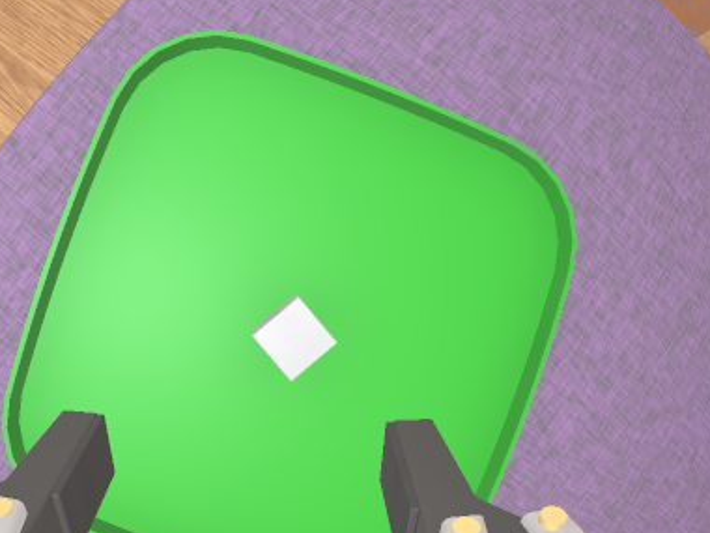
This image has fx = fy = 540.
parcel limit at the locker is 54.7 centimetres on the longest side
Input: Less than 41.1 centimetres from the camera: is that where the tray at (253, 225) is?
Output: Yes
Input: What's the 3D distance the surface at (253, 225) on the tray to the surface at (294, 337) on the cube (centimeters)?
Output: 6.2 centimetres
